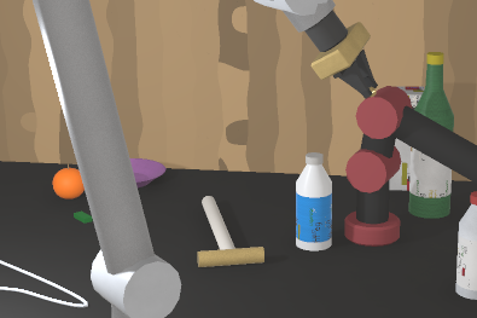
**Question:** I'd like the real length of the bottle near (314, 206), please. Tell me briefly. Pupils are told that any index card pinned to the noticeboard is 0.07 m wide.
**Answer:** 0.17 m, roughly.

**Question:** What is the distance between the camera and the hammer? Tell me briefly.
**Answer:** I'd say 1.98 m.

